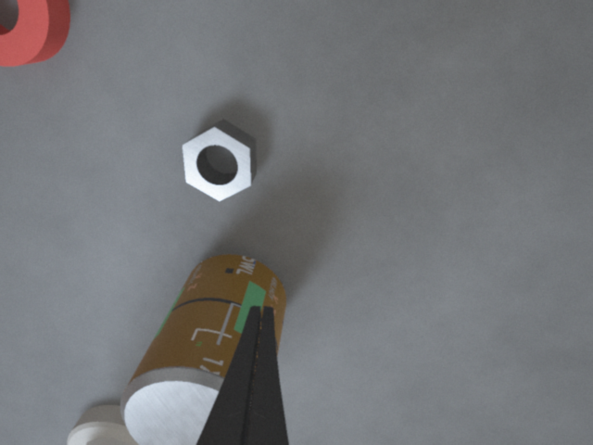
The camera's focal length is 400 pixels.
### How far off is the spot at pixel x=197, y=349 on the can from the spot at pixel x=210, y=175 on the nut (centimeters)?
Around 10.2 centimetres

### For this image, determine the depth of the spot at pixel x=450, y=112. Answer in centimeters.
Around 22.8 centimetres

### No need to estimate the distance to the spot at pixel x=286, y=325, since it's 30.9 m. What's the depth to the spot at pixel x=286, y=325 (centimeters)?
About 30.9 centimetres, going by the photo. Is 30.9 m a typo?

